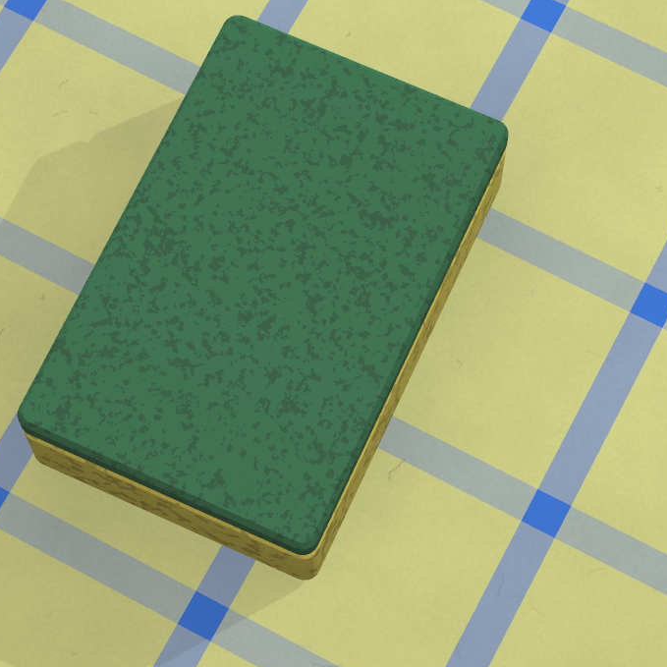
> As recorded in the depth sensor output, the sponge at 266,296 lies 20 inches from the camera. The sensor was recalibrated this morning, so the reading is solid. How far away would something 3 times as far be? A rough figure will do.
It works out to 60 inches.
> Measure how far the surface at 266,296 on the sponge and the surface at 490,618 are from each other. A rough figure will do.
A string stretched from the surface at 266,296 on the sponge to the surface at 490,618 would measure 4 inches.
